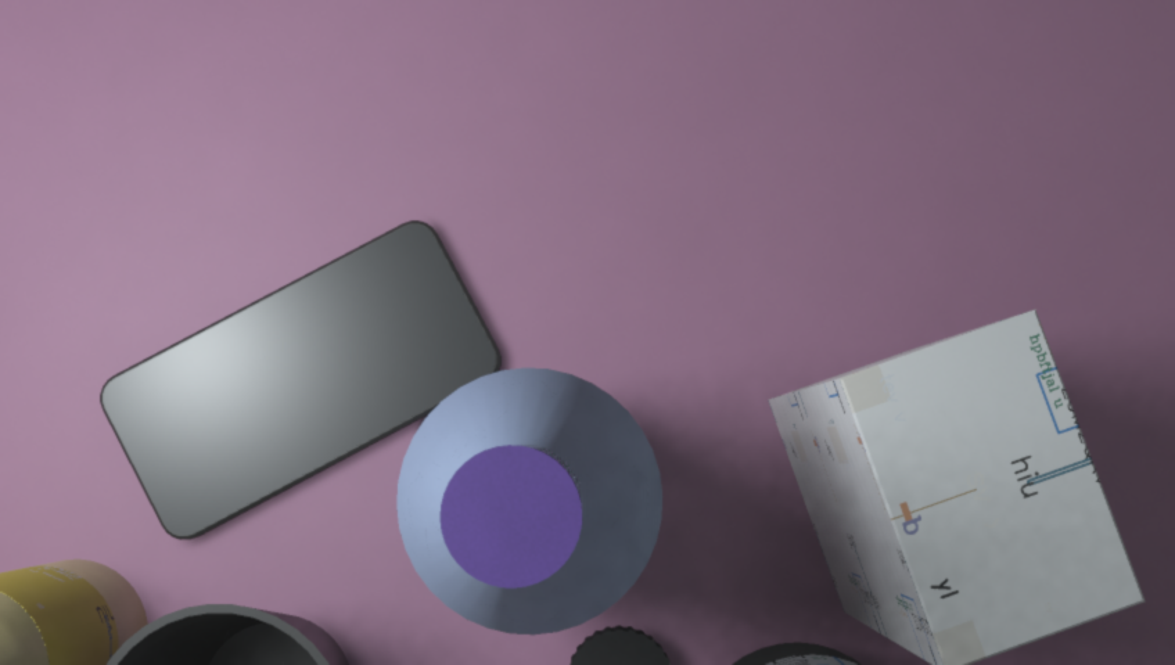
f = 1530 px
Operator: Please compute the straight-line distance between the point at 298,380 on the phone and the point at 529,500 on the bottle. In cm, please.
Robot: Around 31.3 cm, point to point.
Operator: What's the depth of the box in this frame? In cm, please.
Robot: The camera is 44.8 cm from the box.
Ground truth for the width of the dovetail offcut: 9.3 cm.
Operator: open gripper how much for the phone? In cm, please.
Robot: 7.3 cm wide.
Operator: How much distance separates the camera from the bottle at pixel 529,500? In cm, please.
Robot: Its depth is about 32.2 cm.
